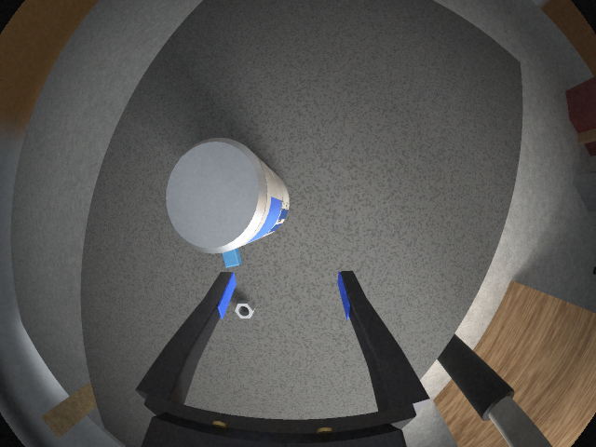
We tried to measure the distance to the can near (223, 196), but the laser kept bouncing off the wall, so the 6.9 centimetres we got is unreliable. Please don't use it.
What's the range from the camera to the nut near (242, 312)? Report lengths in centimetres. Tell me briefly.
The depth at the nut near (242, 312) is 23.7 centimetres.
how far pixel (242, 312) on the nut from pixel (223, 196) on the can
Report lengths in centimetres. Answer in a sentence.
Taking depth into account, pixel (242, 312) on the nut and pixel (223, 196) on the can are 16.7 centimetres apart.
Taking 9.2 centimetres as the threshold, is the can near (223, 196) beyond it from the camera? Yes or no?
Yes.
